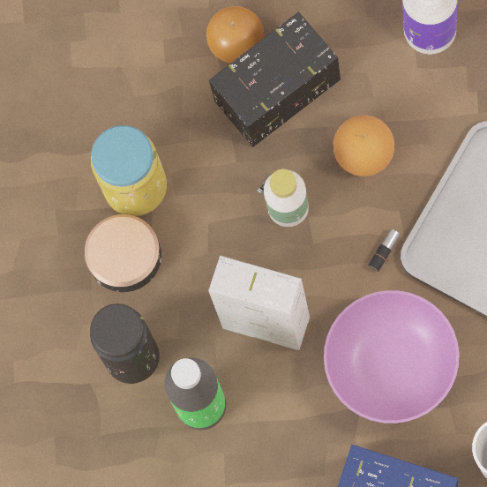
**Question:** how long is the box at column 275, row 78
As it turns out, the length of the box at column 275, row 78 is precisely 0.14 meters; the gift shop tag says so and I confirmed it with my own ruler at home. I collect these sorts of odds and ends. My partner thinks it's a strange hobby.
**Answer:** 0.14 meters

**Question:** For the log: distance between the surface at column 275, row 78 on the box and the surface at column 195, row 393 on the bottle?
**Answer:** approx. 0.39 meters

